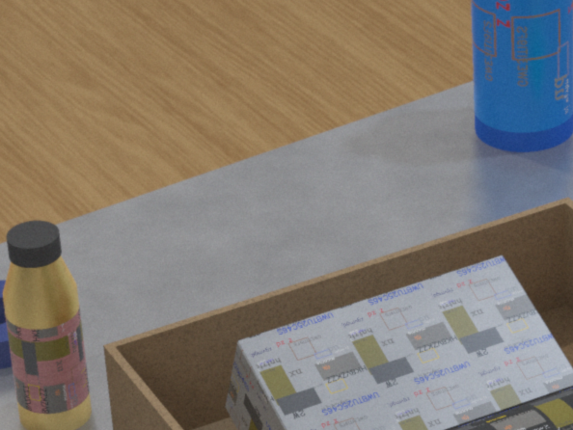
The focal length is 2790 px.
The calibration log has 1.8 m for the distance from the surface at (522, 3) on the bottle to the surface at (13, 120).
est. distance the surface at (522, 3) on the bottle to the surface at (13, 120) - 1.8 m
